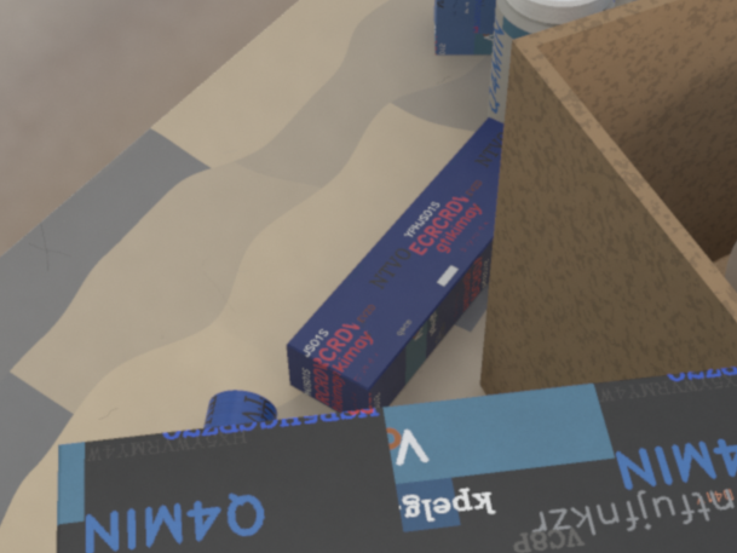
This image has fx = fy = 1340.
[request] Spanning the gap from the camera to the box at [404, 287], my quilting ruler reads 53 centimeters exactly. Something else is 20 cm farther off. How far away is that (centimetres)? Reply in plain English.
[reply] That would be 73 cm.
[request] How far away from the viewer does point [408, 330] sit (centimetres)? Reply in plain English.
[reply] The depth is 51.6 cm.
